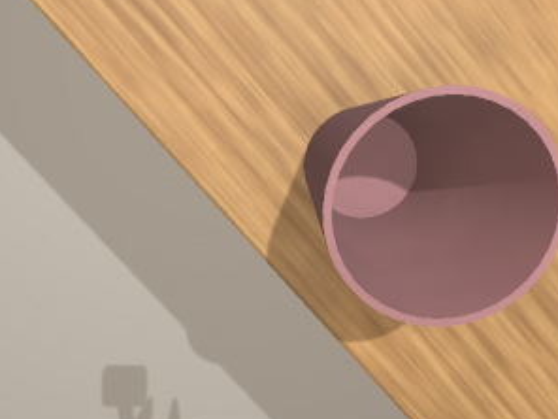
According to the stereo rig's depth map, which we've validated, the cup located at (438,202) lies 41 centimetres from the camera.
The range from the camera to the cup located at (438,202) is 41 centimetres.
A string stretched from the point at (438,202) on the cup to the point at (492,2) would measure 13 centimetres.
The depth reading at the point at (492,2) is 43 centimetres.
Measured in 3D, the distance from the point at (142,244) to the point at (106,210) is 12 centimetres.
